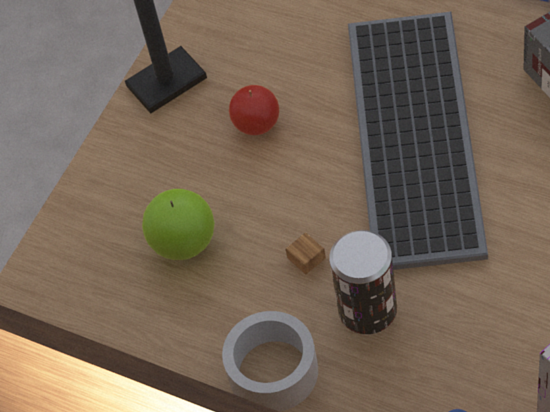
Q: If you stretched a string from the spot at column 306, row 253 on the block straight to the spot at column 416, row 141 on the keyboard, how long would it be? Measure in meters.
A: 0.2
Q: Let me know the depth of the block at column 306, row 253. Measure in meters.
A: 1.83
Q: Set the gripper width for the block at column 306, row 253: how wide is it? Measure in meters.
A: 0.04
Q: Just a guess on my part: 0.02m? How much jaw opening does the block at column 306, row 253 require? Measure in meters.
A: 0.04
